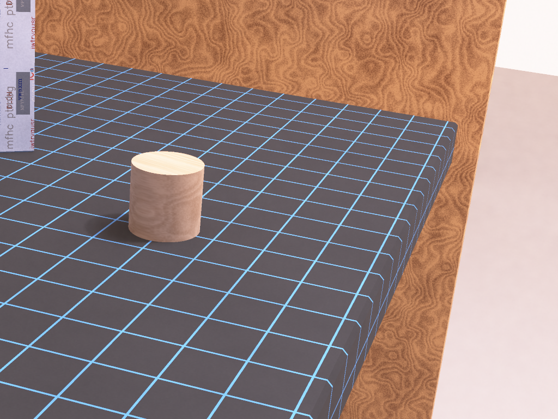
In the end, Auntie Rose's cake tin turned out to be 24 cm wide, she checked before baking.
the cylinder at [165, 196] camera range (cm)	39.6
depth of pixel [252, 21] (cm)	79.3
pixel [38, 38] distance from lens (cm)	85.4
